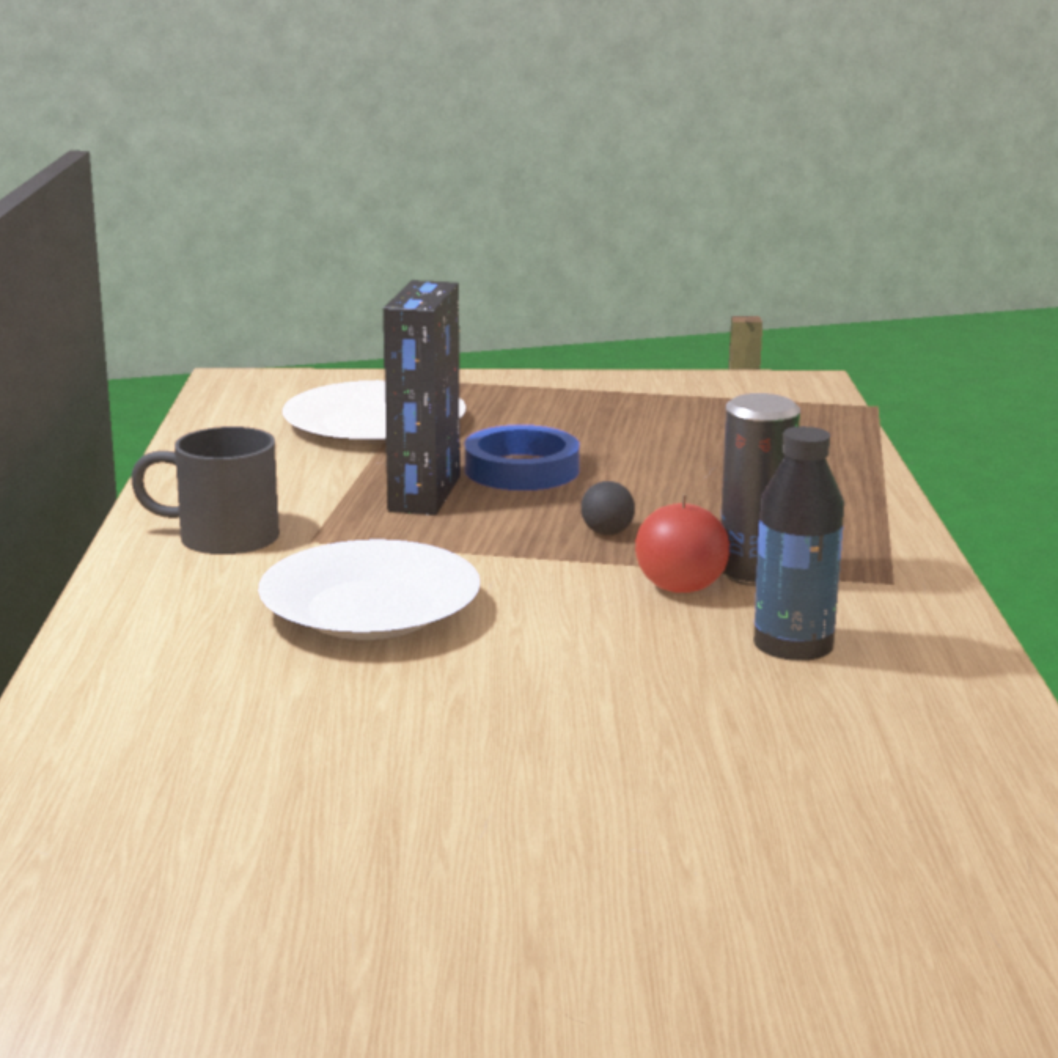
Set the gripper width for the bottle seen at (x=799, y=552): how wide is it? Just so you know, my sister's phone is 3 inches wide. about 2 inches
